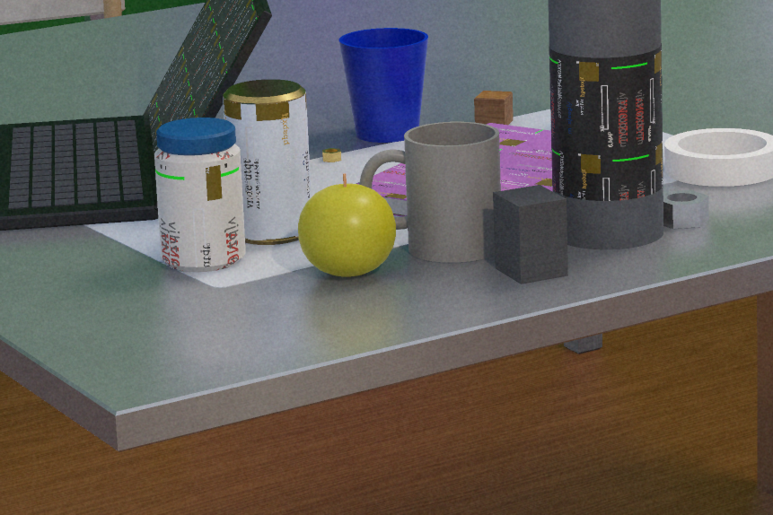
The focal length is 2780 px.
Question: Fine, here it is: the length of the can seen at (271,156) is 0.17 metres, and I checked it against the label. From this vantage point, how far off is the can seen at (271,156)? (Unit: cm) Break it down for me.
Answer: Real size ≈ 17.0 cm (your figure)
Endpoints: (263, 80), (273, 244)
Size in pixels = √((273 - 263)² + (244 - 80)²) = 164 px
Depth = focal length · real size / size in pixels = 2780 · 17.0 / 164 = 288.2 cm
